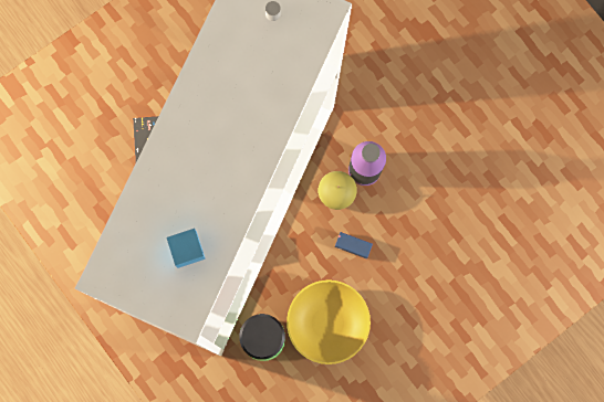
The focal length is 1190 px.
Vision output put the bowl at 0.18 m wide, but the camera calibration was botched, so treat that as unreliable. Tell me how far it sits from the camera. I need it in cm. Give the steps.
Physical size ≈ 14.1 cm
Edge pixels: (299, 351), (357, 293)
Size in the image = sqrt((357 - 299)^2 + (351 - 293)^2) = 82 px
Distance = focal length * physical size / size in the image = 1190 * 14.1 / 82 = 204.6 cm
